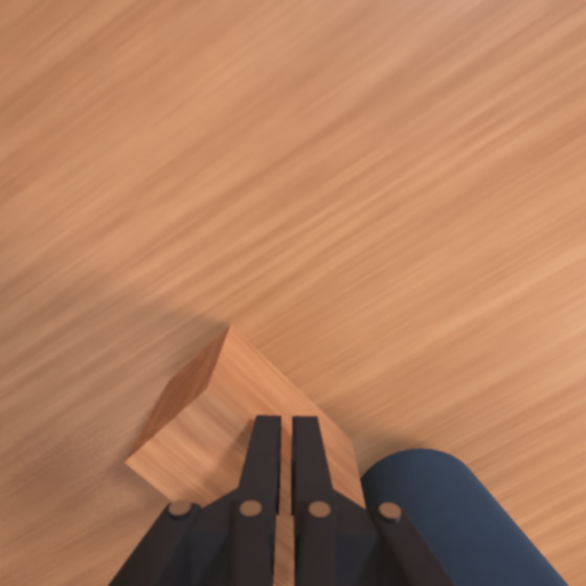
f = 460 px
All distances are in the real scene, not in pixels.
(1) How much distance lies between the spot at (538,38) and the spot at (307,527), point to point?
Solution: ~17.4 centimeters
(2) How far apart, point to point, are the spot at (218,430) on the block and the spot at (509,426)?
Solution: ~13.7 centimeters
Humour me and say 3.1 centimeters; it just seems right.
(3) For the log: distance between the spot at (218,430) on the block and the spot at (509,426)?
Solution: ~13.7 centimeters
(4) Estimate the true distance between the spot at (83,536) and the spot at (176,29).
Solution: ~22.8 centimeters
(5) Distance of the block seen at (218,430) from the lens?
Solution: ~14.3 centimeters
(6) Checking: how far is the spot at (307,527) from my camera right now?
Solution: ~9.3 centimeters
